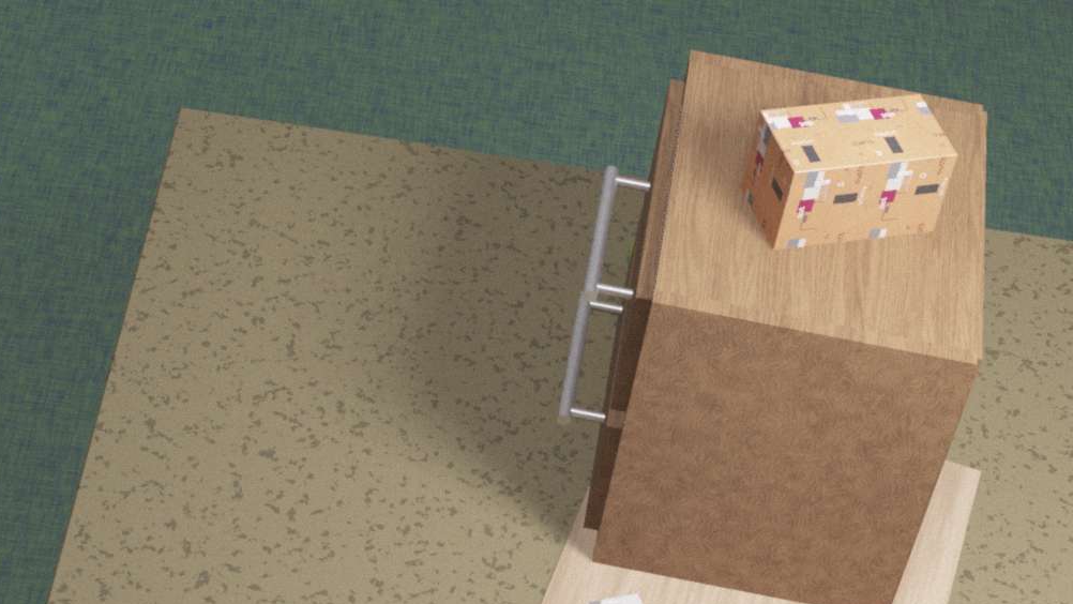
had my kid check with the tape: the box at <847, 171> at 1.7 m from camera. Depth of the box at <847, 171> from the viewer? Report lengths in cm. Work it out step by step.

Distance ~ 170.0 cm, as given
No estimate is needed, so the answer is 170.0 cm.
